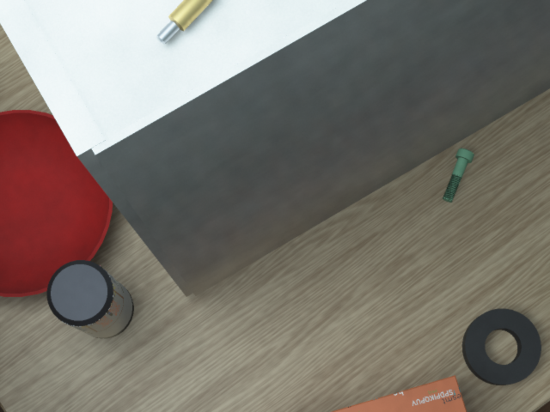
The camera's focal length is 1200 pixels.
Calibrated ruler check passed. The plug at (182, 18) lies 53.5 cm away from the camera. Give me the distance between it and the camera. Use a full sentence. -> The plug at (182, 18) sits 53.5 cm from the camera.
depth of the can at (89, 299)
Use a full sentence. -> Relative to the camera, the can at (89, 299) sits at a depth of 94.7 cm.
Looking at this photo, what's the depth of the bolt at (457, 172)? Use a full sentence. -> The distance from the camera to the bolt at (457, 172) is 108.6 cm.
